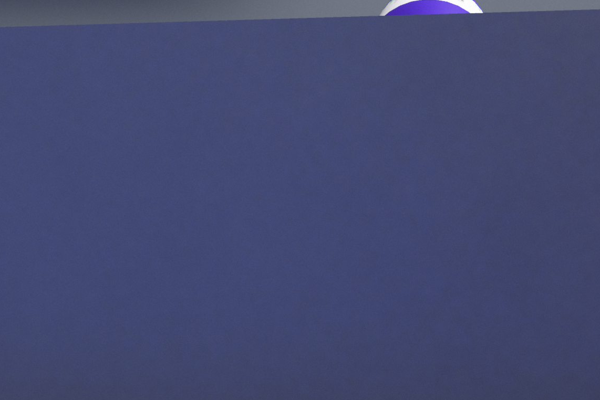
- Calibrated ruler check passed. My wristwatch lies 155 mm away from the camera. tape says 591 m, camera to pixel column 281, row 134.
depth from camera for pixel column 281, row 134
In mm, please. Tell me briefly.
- About 591 mm, going by the photo. Is 591 m a typo?
